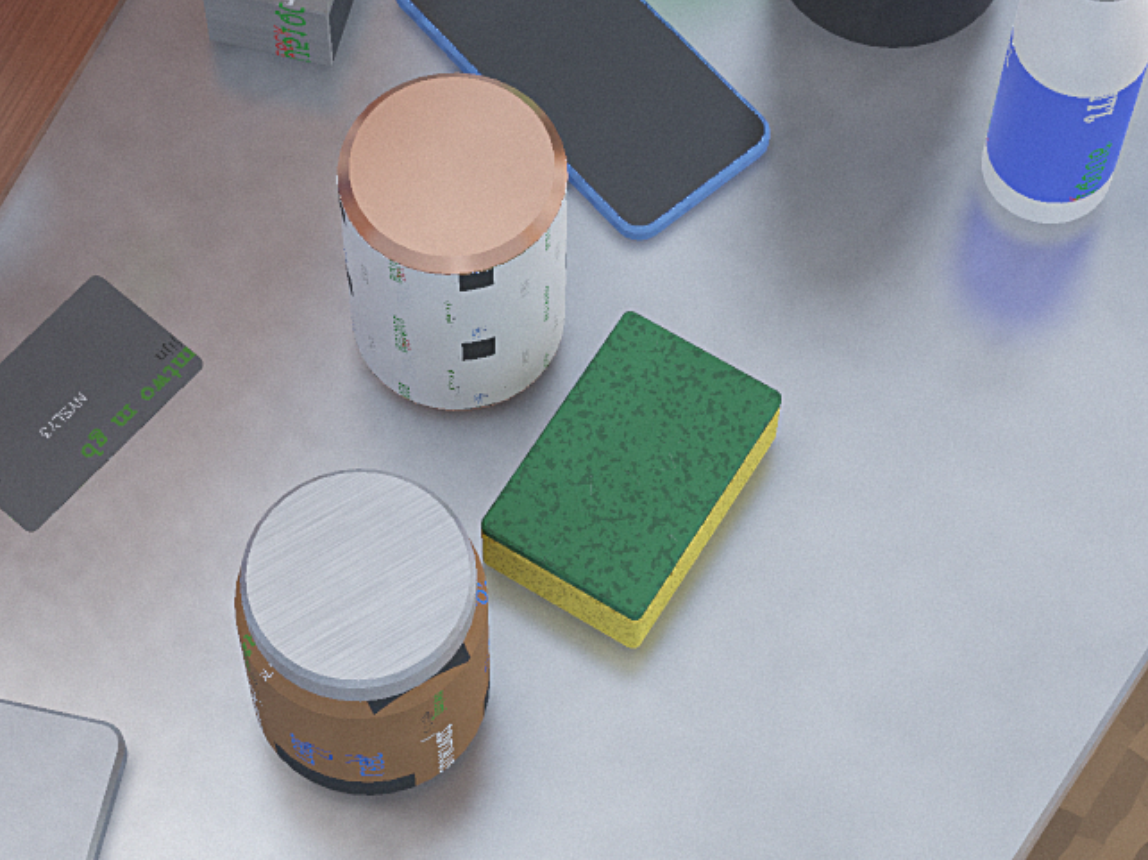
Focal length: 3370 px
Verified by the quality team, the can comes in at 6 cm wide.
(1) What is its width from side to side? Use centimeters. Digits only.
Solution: 6
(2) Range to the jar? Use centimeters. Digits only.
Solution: 85.3
